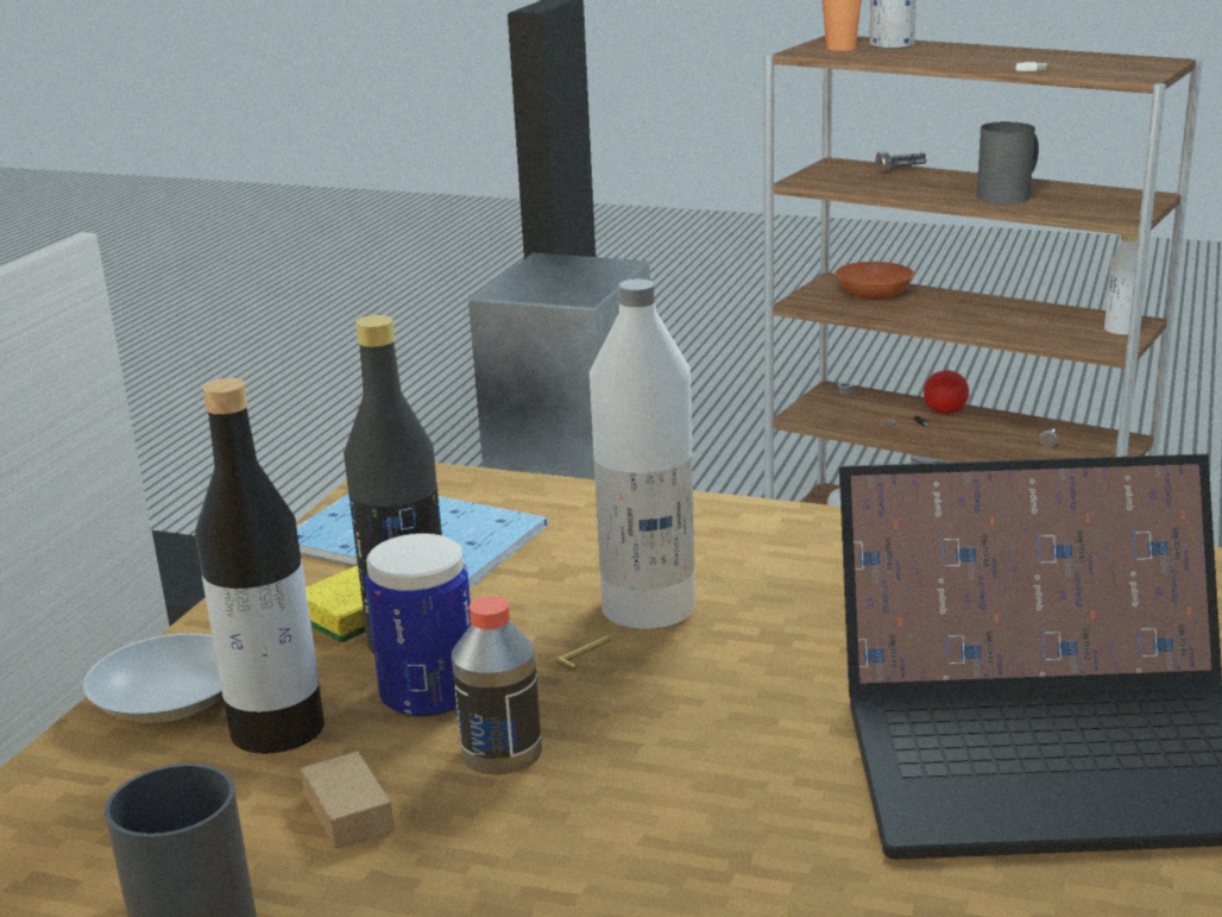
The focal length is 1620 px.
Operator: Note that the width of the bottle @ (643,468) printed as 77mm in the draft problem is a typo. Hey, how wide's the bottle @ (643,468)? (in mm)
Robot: 86
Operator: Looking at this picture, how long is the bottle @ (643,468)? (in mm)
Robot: 316
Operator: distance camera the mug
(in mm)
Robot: 1044
